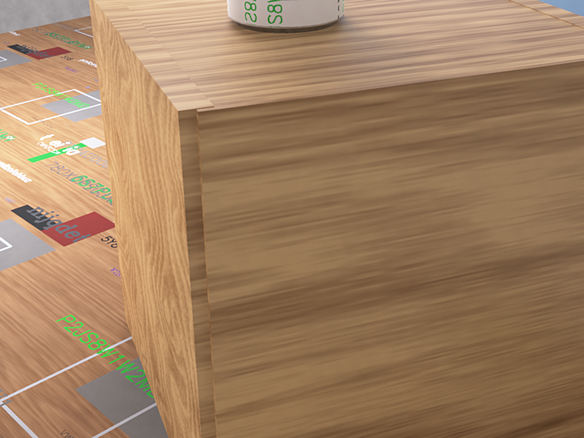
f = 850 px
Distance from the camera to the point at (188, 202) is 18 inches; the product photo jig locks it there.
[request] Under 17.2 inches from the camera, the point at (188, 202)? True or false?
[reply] false
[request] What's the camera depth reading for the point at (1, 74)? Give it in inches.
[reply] The camera is separated from the point at (1, 74) by 59.5 inches.
